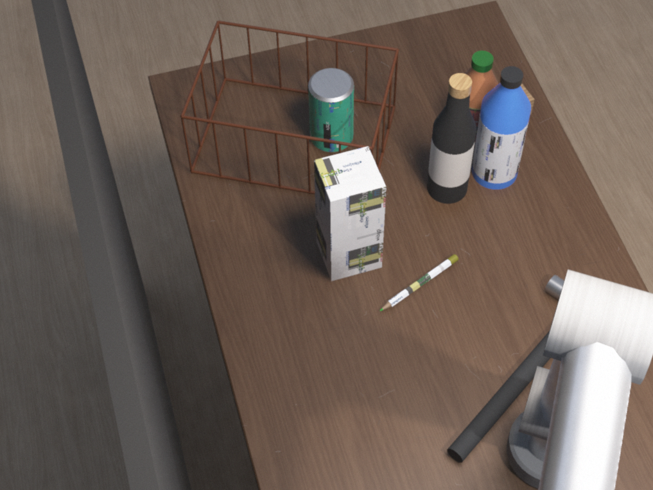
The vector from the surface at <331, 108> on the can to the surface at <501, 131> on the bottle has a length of 0.8ft.
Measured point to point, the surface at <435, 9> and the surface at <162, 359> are 3.7ft apart.
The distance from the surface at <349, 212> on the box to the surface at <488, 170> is 0.9ft.
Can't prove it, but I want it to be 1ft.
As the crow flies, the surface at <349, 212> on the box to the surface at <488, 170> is 0.9ft.
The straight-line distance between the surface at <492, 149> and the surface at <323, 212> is 0.9ft.
